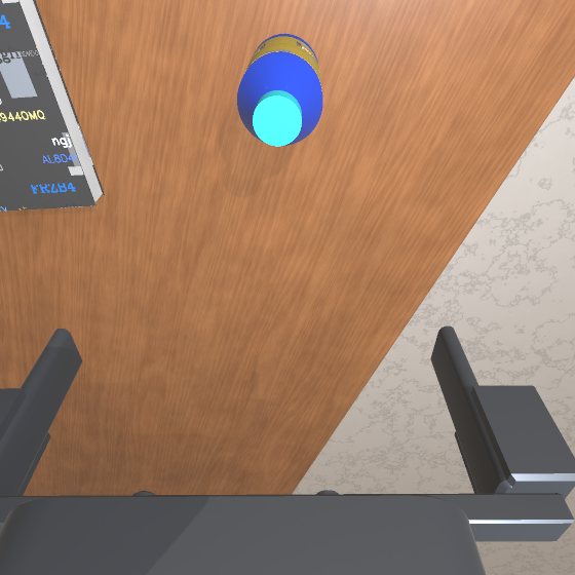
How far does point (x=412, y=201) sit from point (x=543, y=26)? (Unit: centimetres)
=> 17.2
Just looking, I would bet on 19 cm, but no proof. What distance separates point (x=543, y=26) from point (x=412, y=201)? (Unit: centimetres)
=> 17.2
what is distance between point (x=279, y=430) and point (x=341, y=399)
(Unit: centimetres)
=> 12.2
